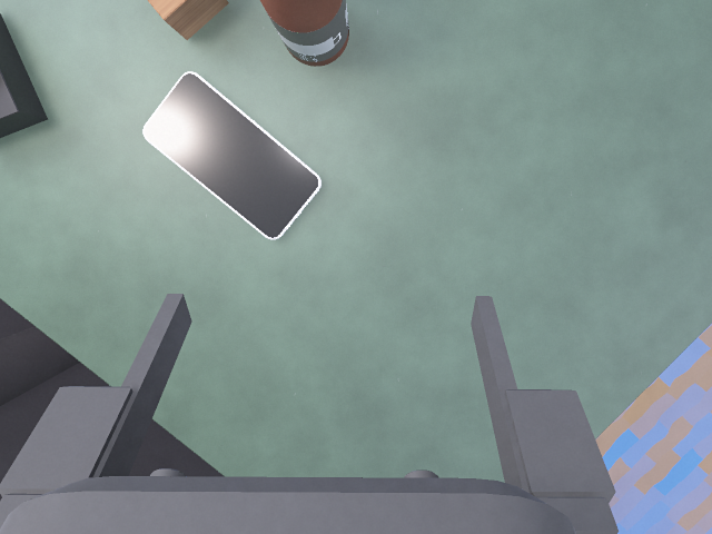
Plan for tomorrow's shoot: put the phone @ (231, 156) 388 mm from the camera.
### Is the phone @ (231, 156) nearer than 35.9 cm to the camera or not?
no

